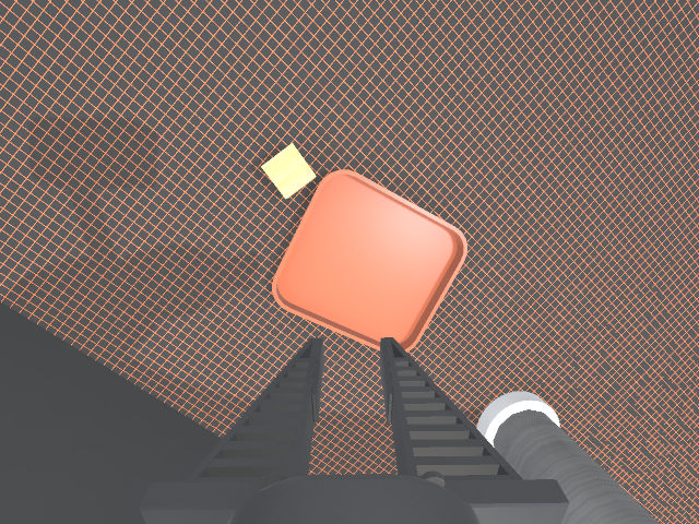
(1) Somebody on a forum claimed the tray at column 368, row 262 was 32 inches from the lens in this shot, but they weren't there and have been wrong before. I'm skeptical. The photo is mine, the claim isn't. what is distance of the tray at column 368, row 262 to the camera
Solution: 12 inches
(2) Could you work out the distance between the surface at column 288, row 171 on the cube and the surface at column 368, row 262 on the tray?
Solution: 4 inches
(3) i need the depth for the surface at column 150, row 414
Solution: 24 inches
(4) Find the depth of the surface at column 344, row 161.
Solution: 12 inches
